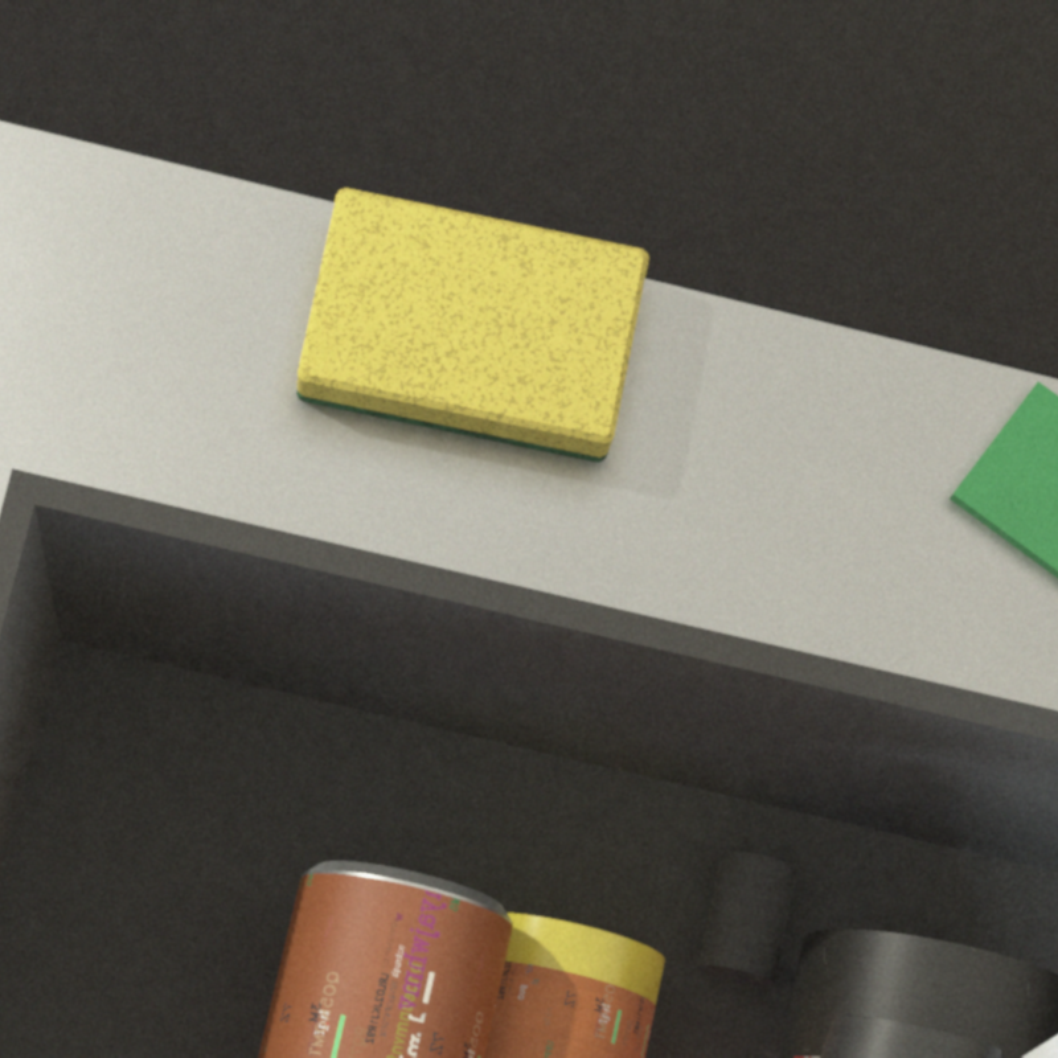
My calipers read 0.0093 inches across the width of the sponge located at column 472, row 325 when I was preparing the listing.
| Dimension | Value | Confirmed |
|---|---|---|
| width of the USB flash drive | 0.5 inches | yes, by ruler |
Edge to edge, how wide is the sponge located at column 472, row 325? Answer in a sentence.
I think there's been a mix-up: it looks like 2.9 inches, not 0.0093 inches.
